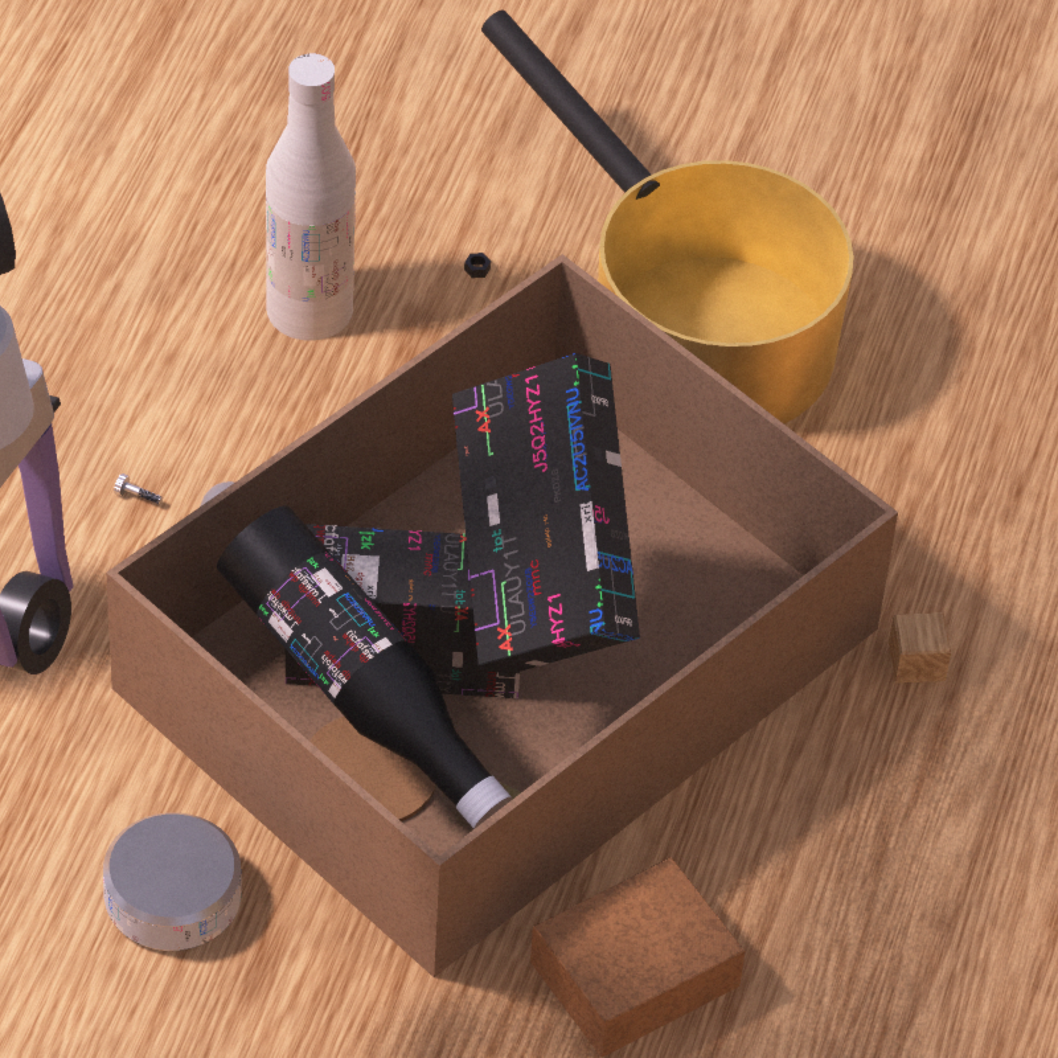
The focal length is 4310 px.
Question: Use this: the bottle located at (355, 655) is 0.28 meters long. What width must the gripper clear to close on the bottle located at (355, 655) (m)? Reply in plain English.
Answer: Edge to edge, the bottle located at (355, 655) spans 0.07 meters.

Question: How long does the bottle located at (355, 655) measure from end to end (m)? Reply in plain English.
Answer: The longest visible dimension of the bottle located at (355, 655) is 0.28 meters.

